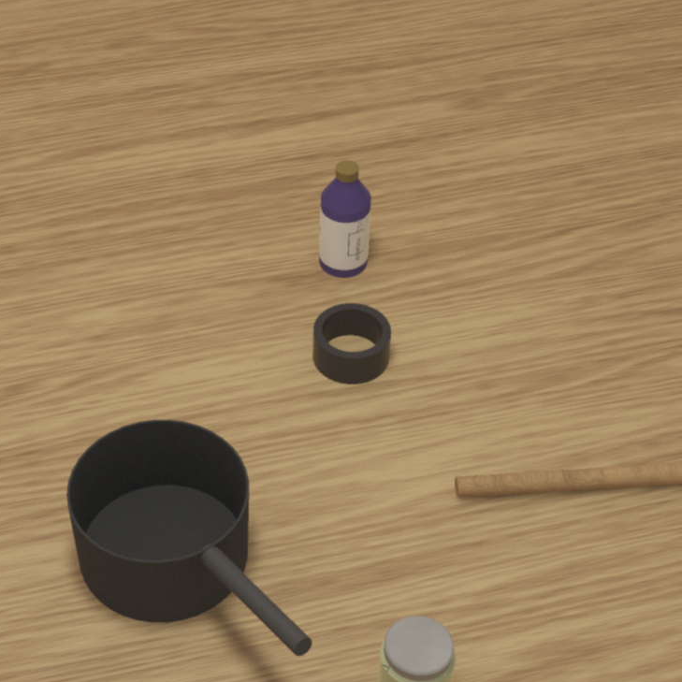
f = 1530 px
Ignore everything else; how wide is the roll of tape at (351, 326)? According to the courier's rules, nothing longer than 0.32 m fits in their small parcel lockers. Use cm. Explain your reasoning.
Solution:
Depth: about 191.0 cm
Endpoints: (312, 343), (389, 343)
Span in pixels = 389 - 312 = 77 px
True span = depth * span in pixels / focal length = 191.0 * 77 / 1530 = 9.6 cm
